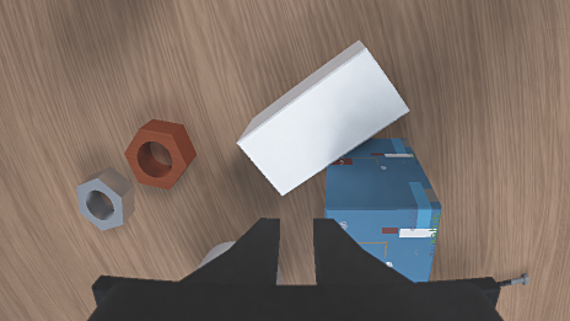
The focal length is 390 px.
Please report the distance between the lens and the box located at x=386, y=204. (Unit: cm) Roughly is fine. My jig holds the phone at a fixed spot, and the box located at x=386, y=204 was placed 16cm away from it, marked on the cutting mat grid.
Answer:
Depth: 16cm.
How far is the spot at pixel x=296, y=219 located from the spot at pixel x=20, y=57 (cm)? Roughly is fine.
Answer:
It comes to 25cm.
